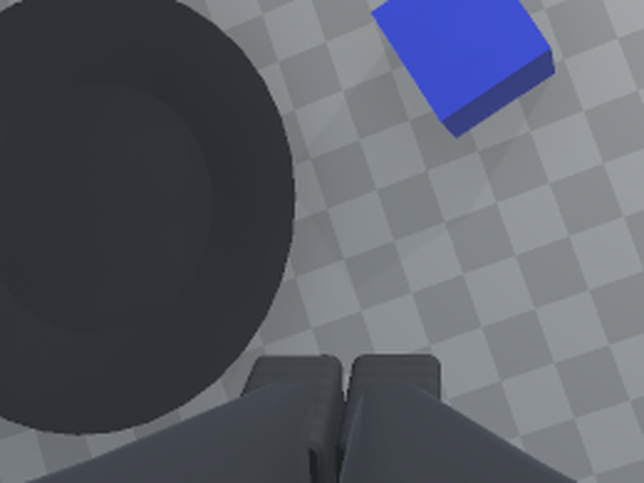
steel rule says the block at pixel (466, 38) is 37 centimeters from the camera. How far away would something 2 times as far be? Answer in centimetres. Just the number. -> 74
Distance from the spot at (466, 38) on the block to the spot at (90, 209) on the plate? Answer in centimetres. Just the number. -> 23
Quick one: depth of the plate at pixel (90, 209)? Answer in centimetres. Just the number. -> 48
